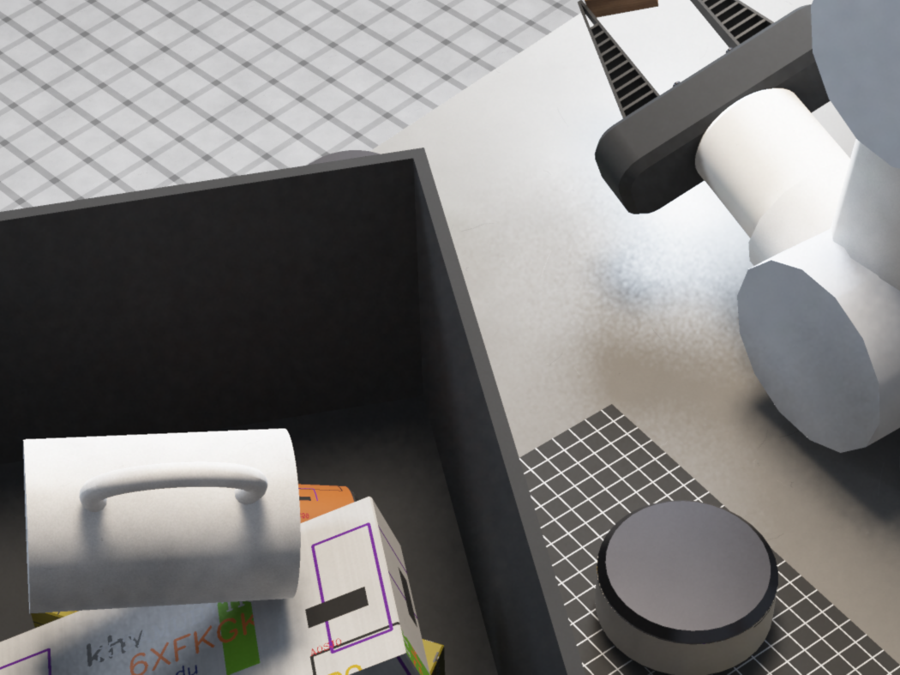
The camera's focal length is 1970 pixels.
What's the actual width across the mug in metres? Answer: 0.072m
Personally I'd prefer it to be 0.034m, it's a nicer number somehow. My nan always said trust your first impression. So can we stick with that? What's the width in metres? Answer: 0.072m
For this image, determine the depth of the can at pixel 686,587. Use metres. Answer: 0.92m
